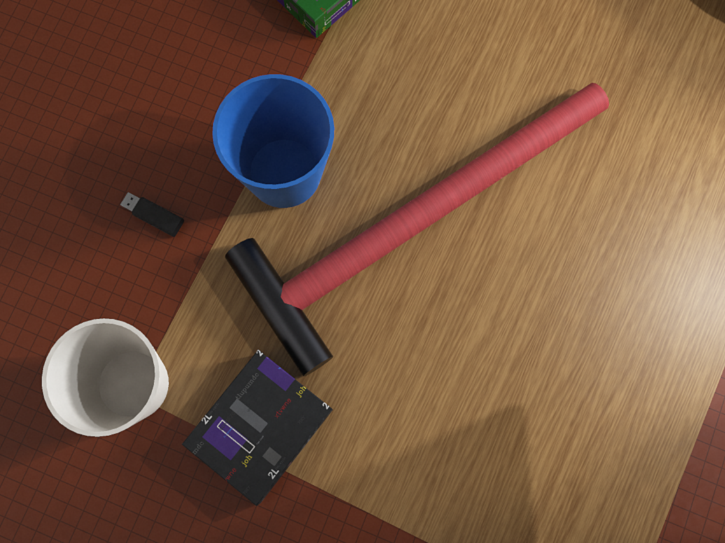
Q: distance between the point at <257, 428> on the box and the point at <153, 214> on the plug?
Just about 187 millimetres.
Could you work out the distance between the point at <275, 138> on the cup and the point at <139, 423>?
About 246 millimetres.
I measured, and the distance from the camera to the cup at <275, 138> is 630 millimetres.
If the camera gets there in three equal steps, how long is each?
Going by the figure you gave, it's 210 millimetres.
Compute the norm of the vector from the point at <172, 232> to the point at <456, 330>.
Straight line: 233 millimetres.
